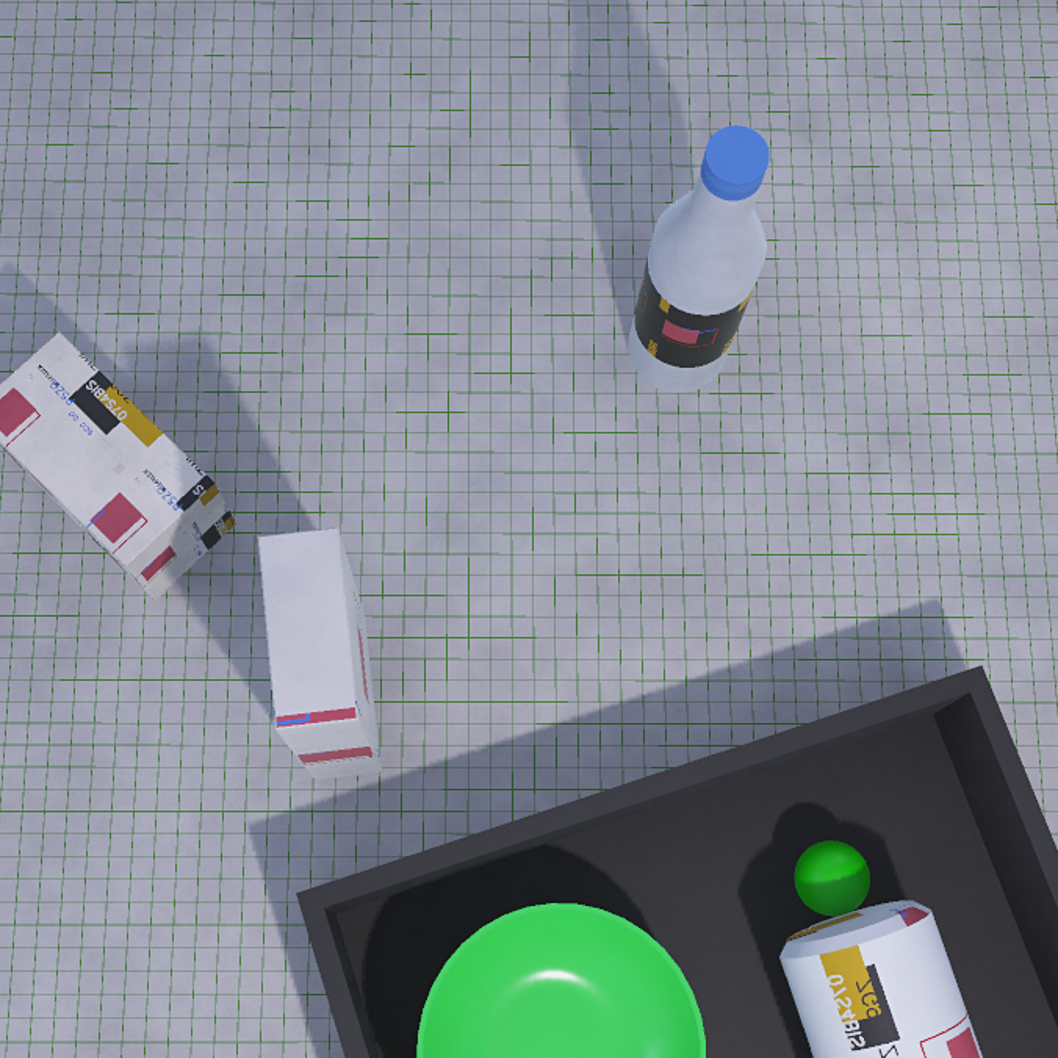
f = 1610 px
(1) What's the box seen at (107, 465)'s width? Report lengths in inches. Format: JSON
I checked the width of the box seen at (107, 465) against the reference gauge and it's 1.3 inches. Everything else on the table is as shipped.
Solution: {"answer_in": 1.3}
